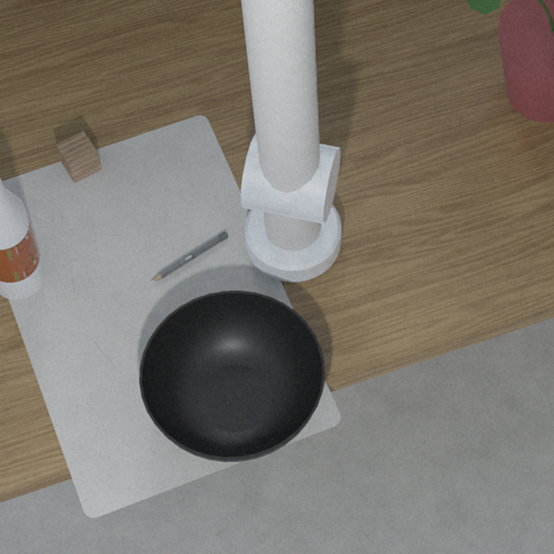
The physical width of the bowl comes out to 0.6 ft.
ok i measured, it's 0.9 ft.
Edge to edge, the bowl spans 0.9 ft.
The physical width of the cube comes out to 0.2 ft.
